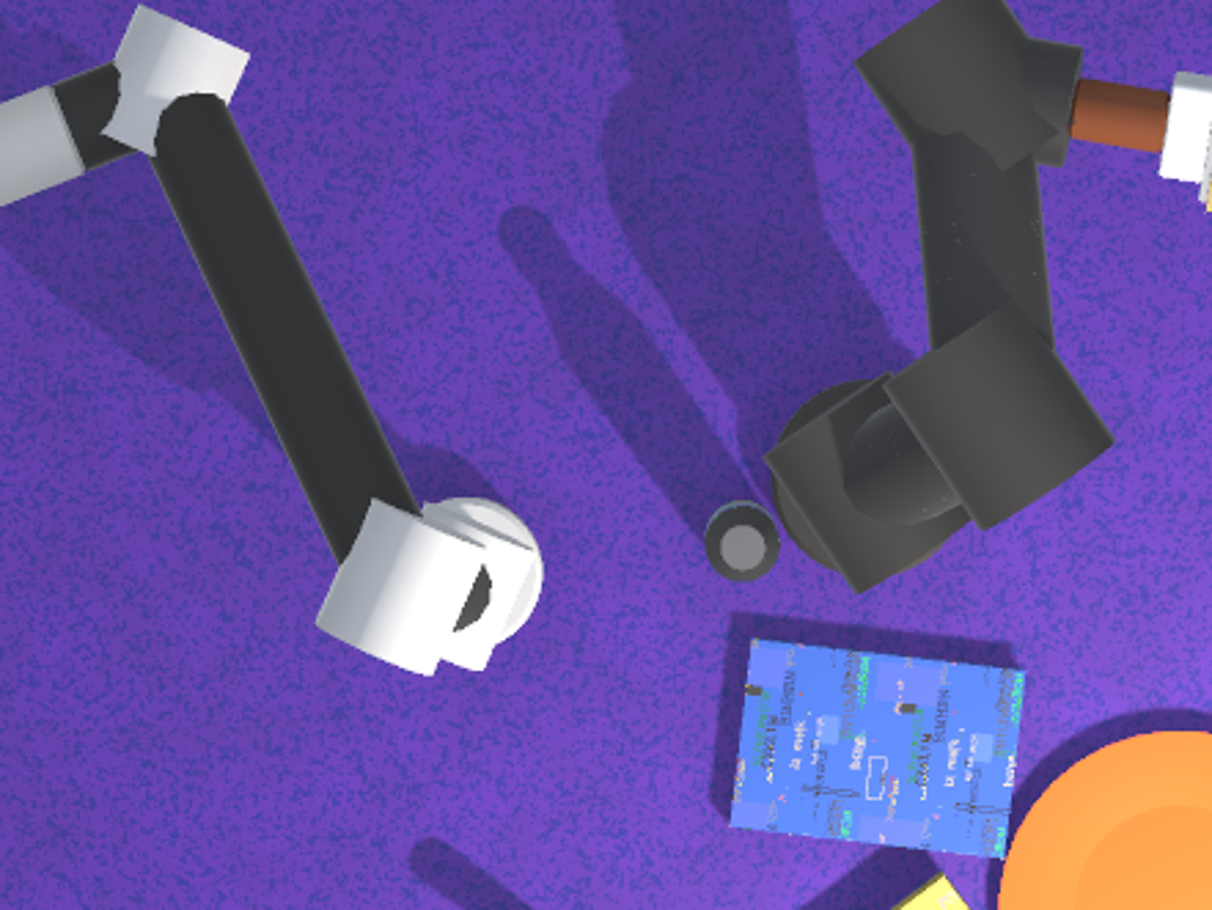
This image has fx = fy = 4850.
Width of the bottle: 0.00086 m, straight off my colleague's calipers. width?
0.00086 m can't be right. It looks like about 0.05 m.
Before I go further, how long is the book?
0.19 m
